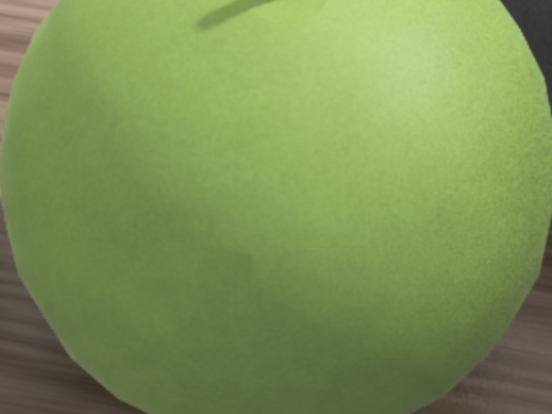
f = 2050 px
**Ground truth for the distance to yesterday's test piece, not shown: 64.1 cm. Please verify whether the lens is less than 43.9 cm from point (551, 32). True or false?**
True

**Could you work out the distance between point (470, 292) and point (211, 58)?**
Approx. 4.8 cm

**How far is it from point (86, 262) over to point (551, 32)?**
Approx. 12.1 cm

